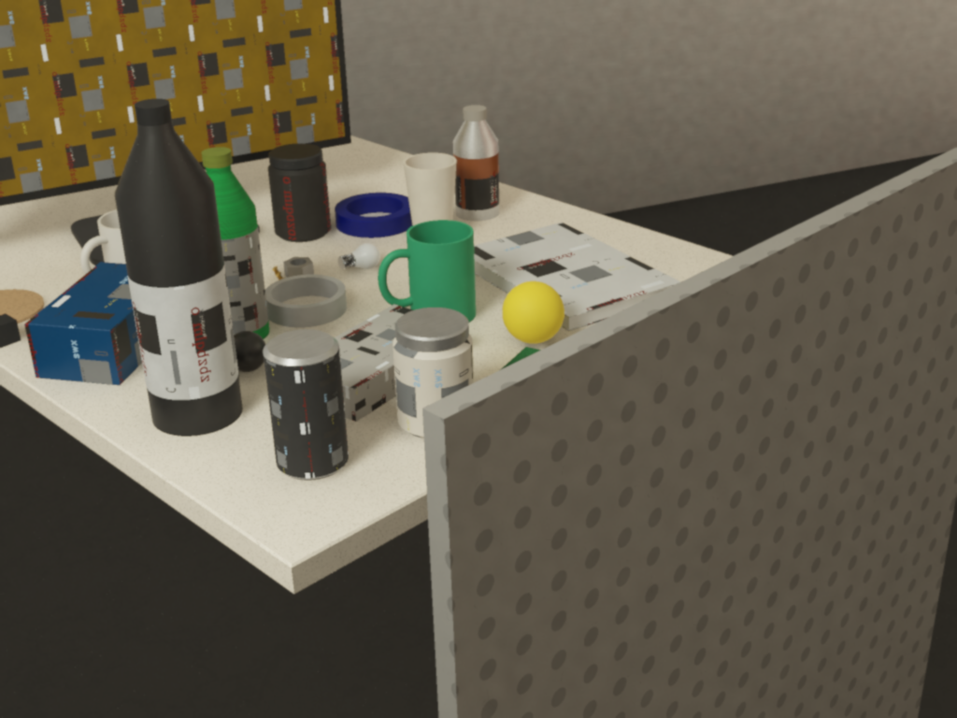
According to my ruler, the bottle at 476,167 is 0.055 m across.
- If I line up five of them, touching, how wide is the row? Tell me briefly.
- That would be 0.275 m.
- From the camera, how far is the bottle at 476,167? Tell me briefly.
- The camera is 1.659 m from the bottle at 476,167.
